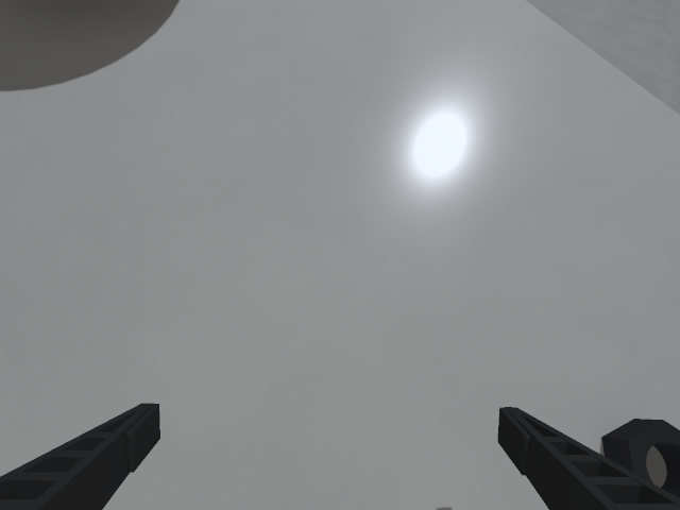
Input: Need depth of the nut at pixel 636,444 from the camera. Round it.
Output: 12 cm
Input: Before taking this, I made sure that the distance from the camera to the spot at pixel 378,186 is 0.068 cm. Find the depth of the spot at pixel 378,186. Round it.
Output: I think there's been a mix-up: it looks like 17 cm, not 0.068 cm.
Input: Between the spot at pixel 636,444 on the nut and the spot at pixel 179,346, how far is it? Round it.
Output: 16 cm
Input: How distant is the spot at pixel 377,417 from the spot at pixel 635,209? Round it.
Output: 15 cm
